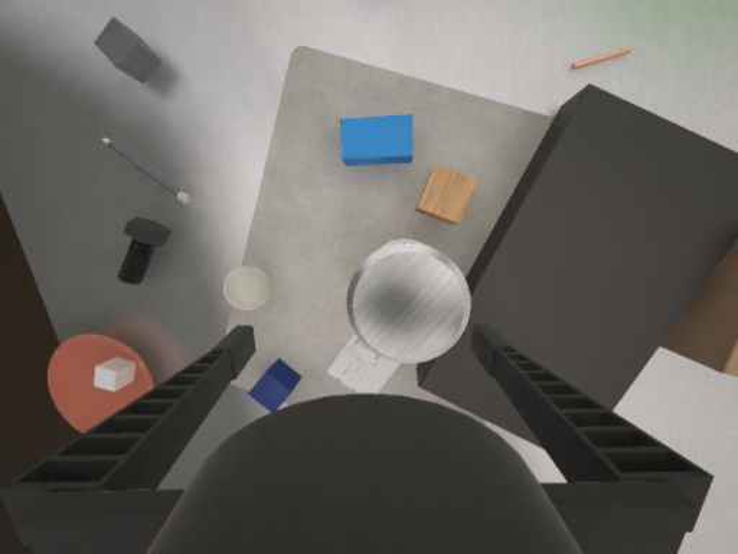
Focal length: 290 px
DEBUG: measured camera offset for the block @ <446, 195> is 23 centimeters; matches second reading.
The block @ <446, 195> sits 23 centimeters from the camera.
